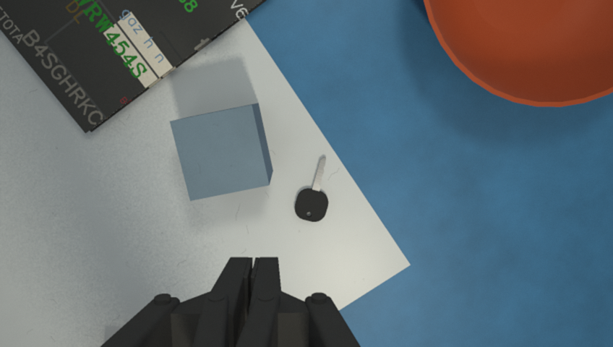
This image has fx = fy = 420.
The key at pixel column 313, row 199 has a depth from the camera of 0.327 metres.
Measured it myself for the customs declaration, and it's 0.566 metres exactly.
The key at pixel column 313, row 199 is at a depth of 0.566 metres.
